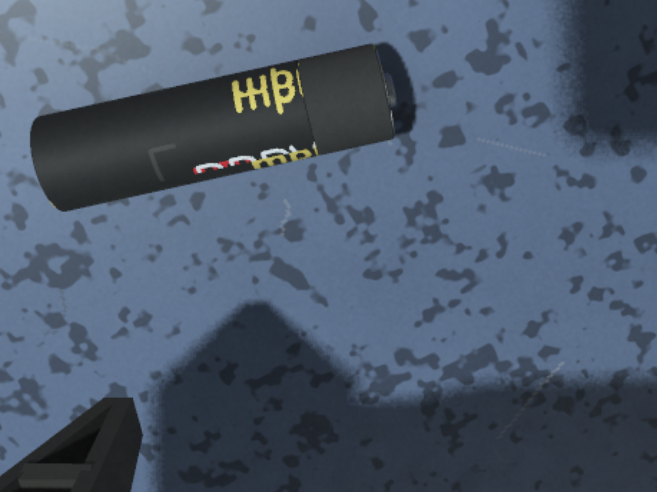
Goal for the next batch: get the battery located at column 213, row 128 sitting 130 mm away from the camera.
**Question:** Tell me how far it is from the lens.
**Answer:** About 116 mm

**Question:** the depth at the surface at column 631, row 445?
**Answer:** About 154 mm

